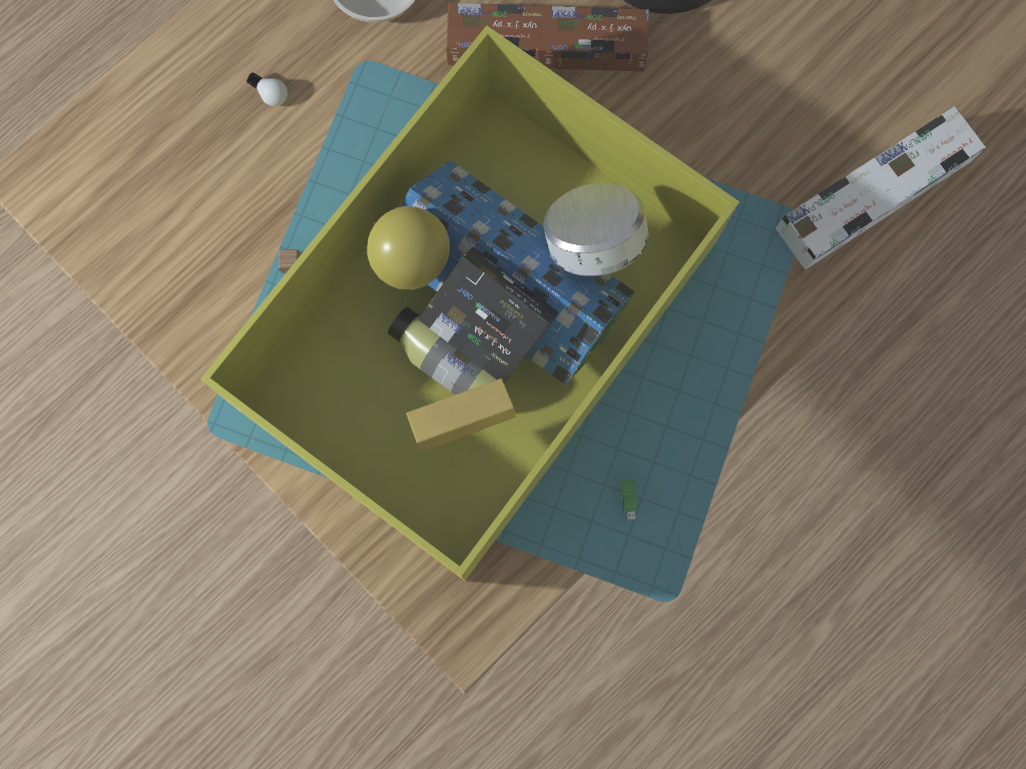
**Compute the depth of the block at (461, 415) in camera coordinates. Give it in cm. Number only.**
101.6

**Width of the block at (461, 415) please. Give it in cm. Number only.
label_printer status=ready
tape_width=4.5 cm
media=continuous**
3.3

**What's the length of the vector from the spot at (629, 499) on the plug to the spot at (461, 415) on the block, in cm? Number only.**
18

